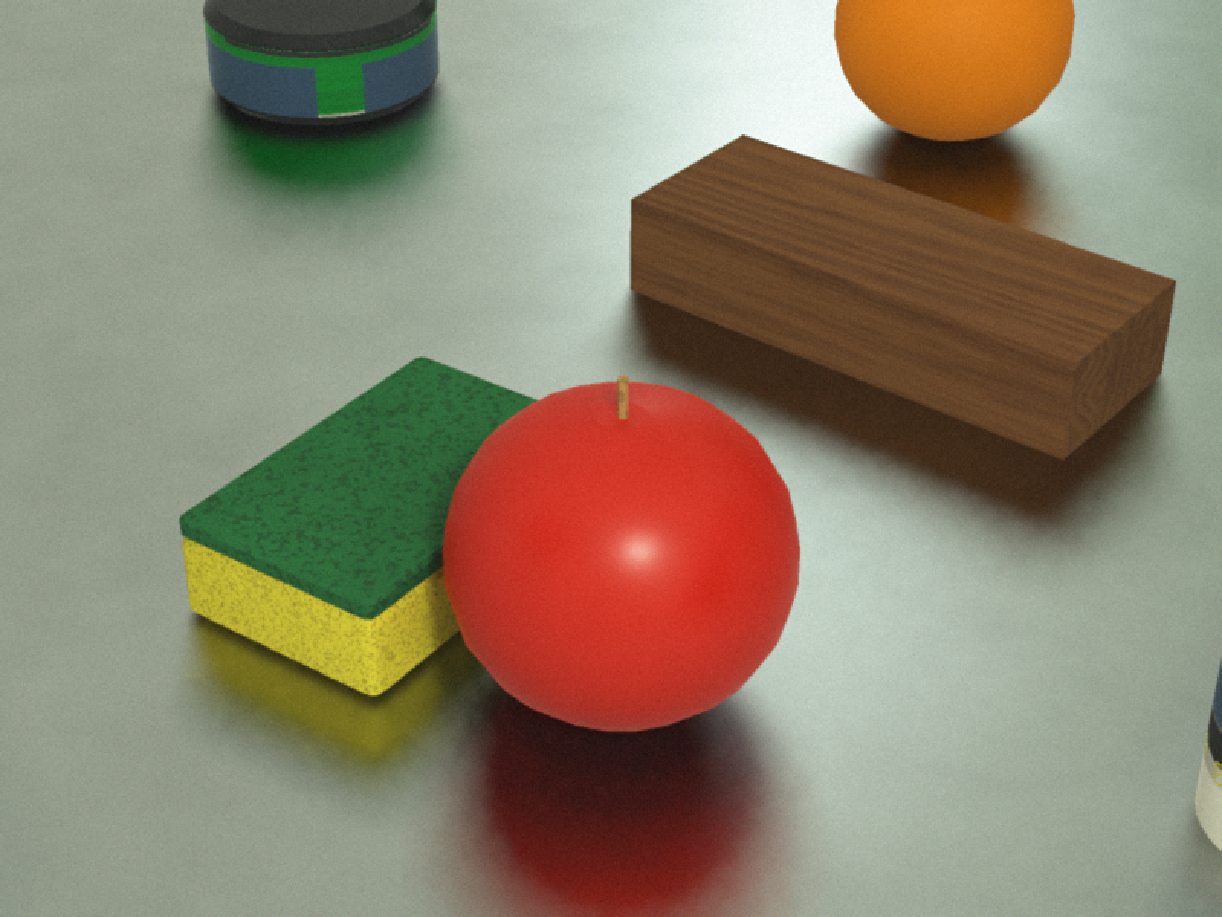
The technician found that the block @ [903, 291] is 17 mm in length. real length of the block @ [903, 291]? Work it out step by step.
17 mm can't be right, so I'll go by the picture.
Depth ≈ 69.3 cm
Edges: (632, 202), (1152, 381)
Span in the image = √((1152 − 632)² + (381 − 202)²) = 550 px
Focal length ≈ 2300 px
Physical span = depth × span in the image ÷ focal length = 69.3 × 550 ÷ 2300 = 16.6 cm
